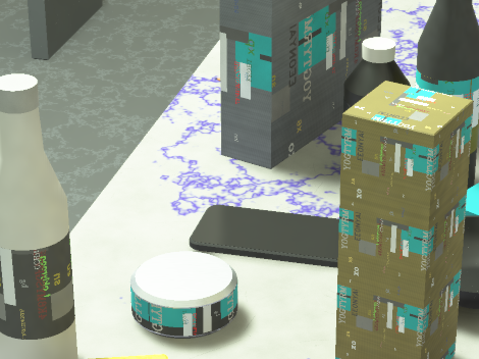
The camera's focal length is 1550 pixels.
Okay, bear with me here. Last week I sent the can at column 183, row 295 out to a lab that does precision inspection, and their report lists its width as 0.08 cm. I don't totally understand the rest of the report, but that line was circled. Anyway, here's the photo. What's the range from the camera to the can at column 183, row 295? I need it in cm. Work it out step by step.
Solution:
0.08 cm can't be right, so I'll go by the picture.
Actual size ≈ 8.3 cm
Opposite edges: (130, 295), (236, 295)
Size in the image = 236 − 130 = 106 px
Distance from the camera = focal length × actual size ÷ size in the image = 1550 × 8.3 ÷ 106 = 121.4 cm
